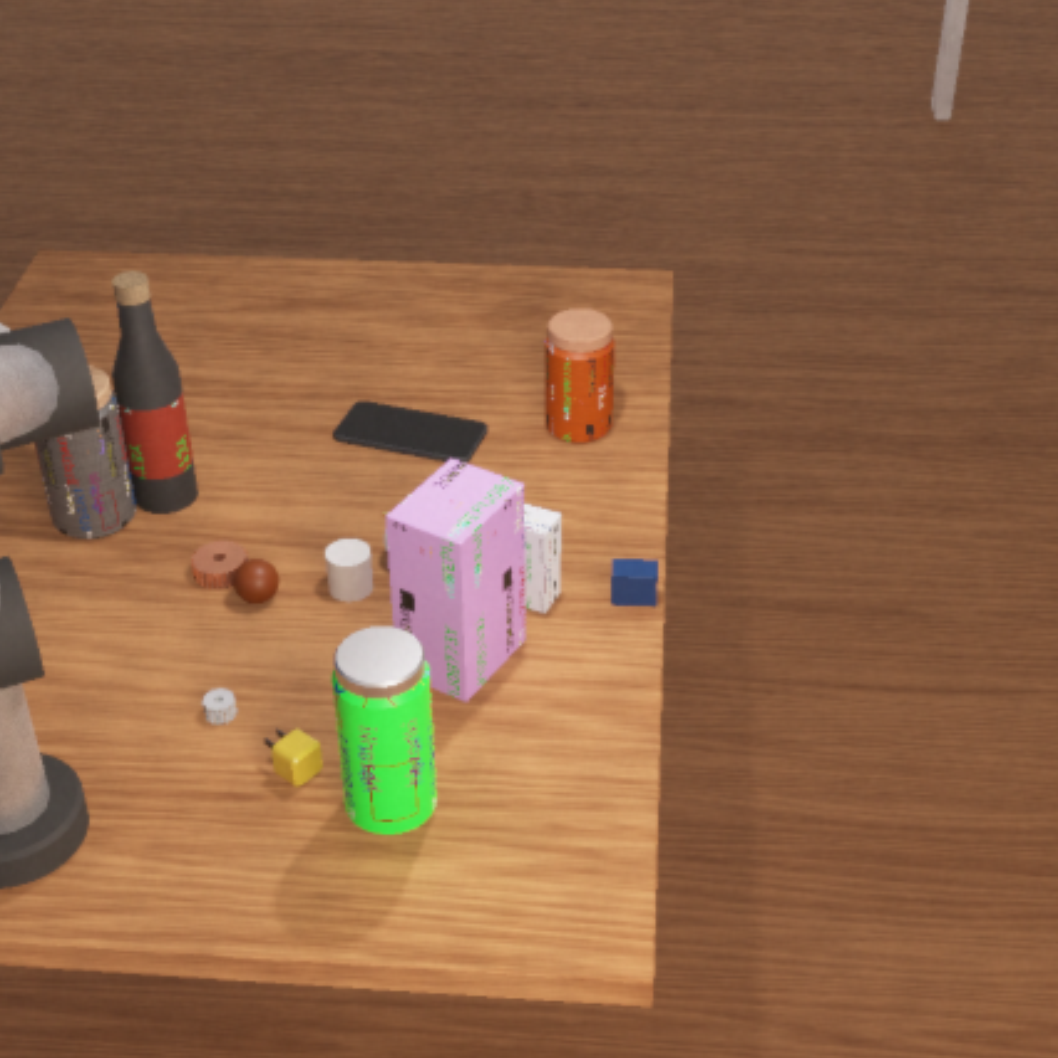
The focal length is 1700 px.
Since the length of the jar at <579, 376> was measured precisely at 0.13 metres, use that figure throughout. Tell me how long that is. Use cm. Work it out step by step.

Real size = 13.0 cm (from the question)
There's nothing to calculate: the length is 13.0 cm.
